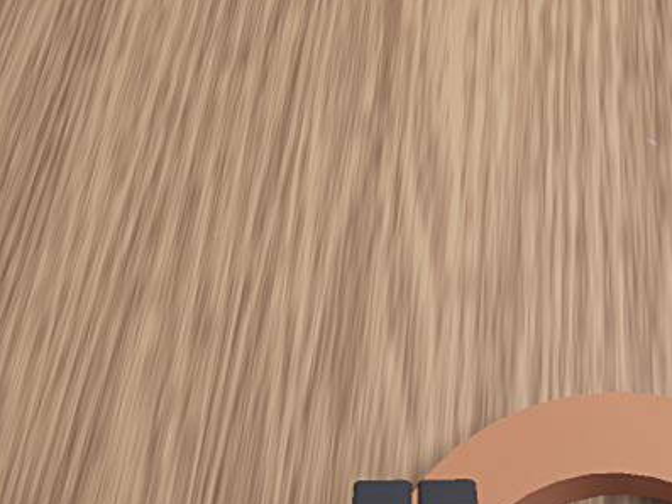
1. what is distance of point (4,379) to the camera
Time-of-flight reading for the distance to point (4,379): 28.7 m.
I think there's been a mix-up: it looks like 28.7 centimeters, not 28.7 m.
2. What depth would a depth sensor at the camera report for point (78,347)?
28.2 centimeters
